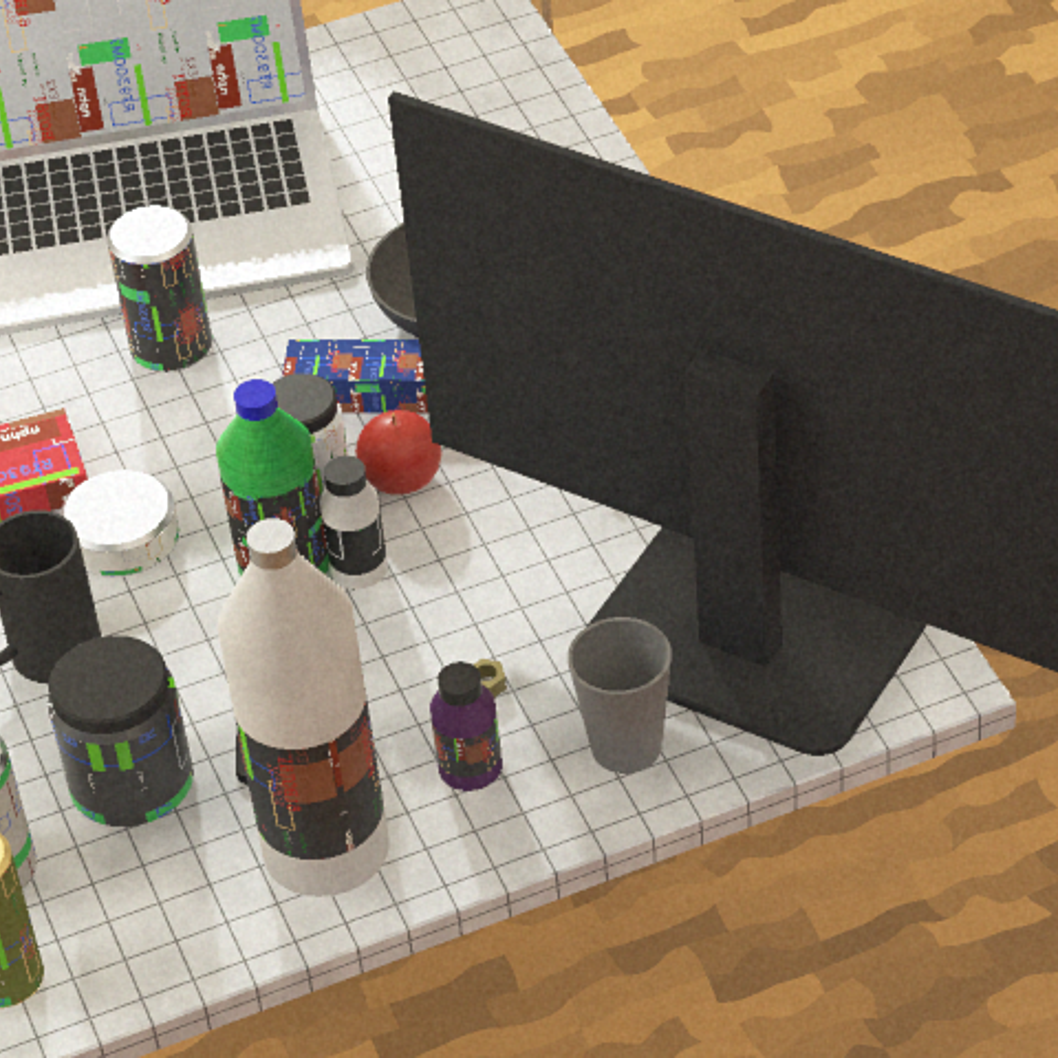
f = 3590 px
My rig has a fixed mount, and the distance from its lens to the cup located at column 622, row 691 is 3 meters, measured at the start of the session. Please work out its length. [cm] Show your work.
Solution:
Depth = 300.0 cm (as stated)
Endpoints: (619, 618), (619, 772)
Size in pixels = 772 - 618 = 154 px
Real size = depth * size in pixels / focal length = 300.0 * 154 / 3590 = 12.9 cm
